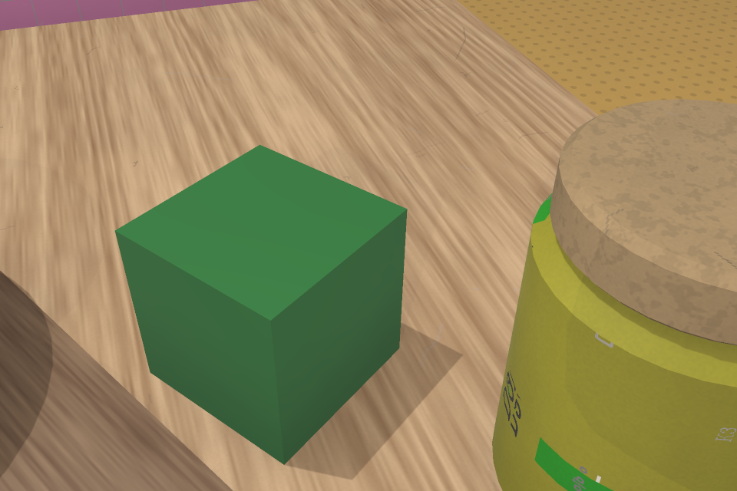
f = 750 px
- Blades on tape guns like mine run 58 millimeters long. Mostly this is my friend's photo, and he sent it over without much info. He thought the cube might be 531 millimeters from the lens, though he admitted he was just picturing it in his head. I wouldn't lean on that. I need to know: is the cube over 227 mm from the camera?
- no
